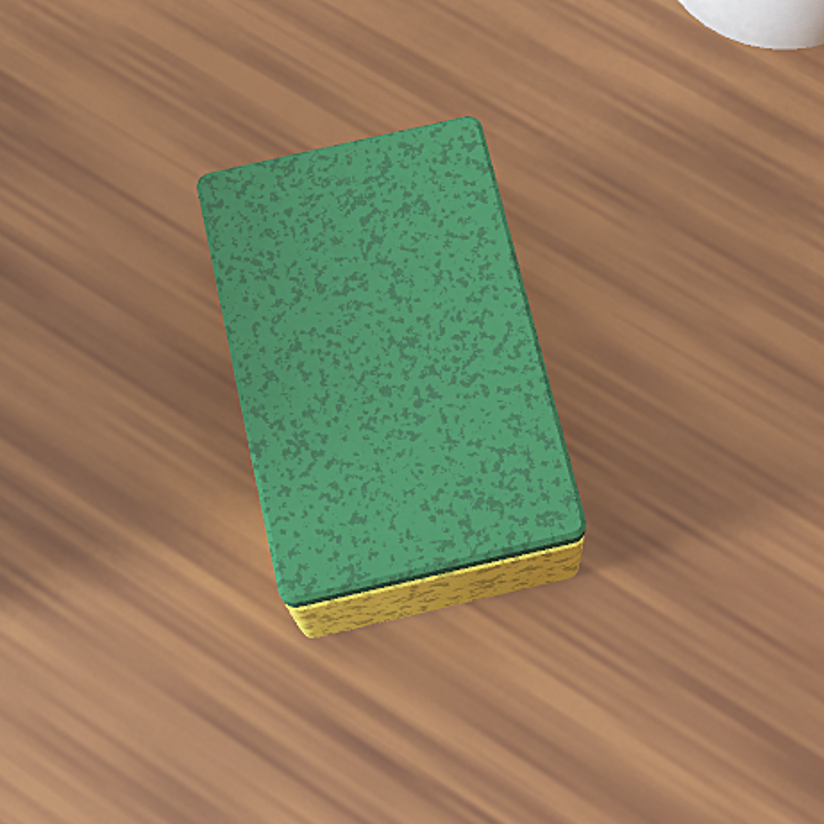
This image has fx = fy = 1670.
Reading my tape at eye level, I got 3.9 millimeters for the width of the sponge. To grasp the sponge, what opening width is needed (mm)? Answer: I think there's been a mix-up: it looks like 59 millimeters, not 3.9 millimeters.
